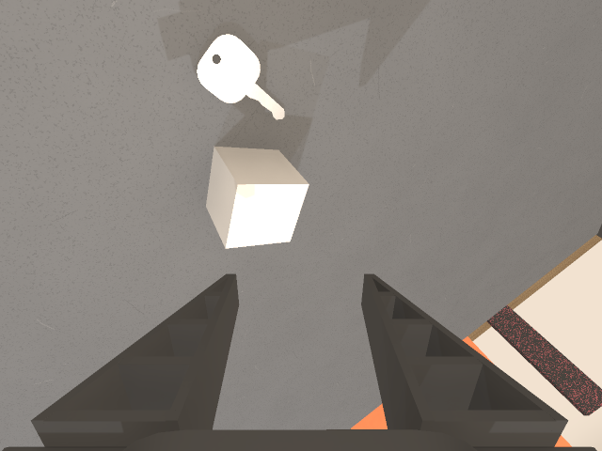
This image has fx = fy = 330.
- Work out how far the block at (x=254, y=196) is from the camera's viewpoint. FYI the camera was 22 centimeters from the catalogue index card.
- roughly 16 centimeters
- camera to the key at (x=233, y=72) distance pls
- roughly 15.5 centimeters
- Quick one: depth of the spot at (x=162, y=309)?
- roughly 23.5 centimeters
